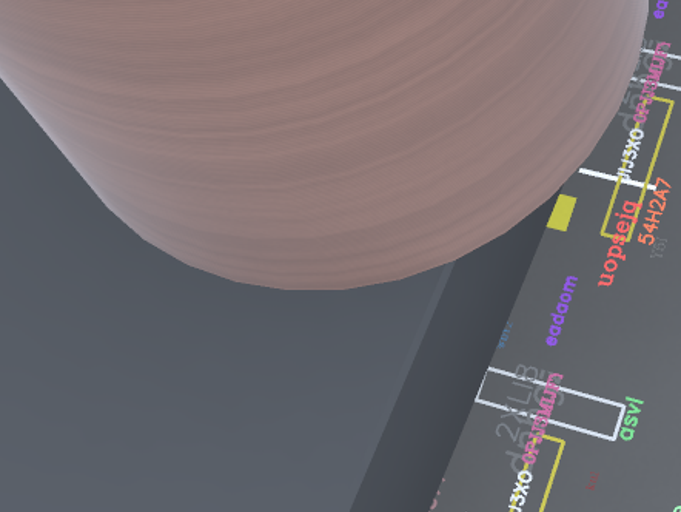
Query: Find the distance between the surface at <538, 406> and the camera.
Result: Roughly 259 millimetres.
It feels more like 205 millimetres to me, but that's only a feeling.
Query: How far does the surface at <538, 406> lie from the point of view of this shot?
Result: Roughly 259 millimetres.
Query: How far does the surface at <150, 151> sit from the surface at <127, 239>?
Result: Roughly 44 millimetres.
